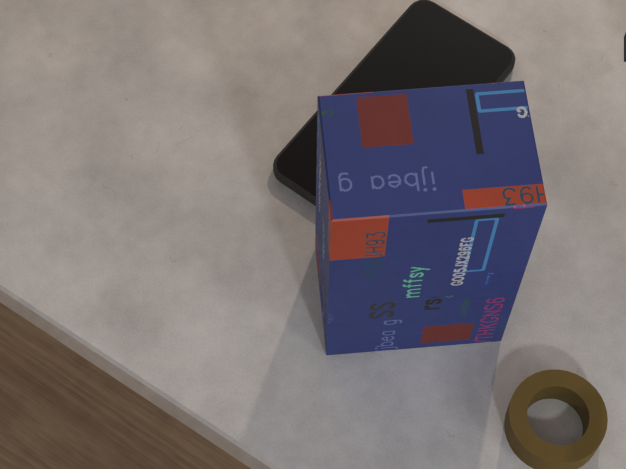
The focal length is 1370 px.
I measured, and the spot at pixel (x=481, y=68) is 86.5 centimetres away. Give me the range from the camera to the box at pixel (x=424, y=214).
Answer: approximately 63.7 centimetres
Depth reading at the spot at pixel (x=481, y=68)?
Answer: 86.5 centimetres
